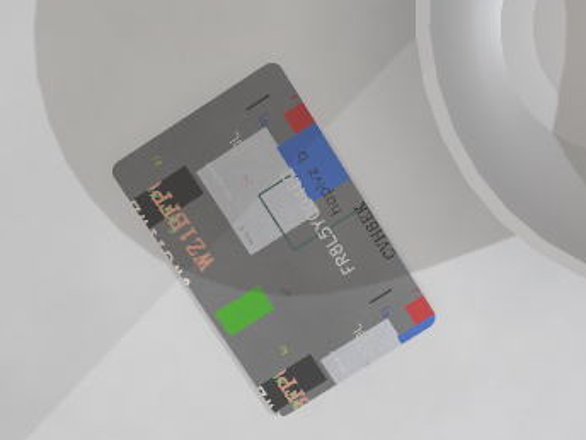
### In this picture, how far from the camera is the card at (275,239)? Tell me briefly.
8.2 inches.

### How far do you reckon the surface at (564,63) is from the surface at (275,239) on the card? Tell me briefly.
approx 3.5 inches

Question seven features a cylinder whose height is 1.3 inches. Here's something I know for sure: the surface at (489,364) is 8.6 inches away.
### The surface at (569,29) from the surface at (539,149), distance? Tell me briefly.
Straight line: 1.3 inches.

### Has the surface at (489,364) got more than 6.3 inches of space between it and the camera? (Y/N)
Y.

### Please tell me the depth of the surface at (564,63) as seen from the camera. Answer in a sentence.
The camera is 8 inches from the surface at (564,63).

